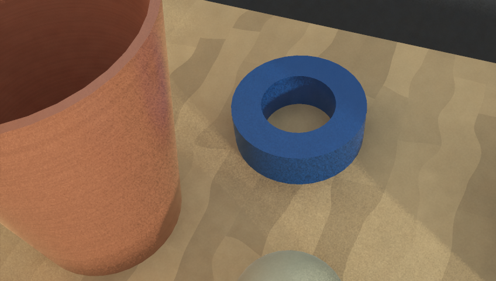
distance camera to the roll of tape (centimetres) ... 22.5
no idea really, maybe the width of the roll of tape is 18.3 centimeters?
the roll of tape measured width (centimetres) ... 5.5
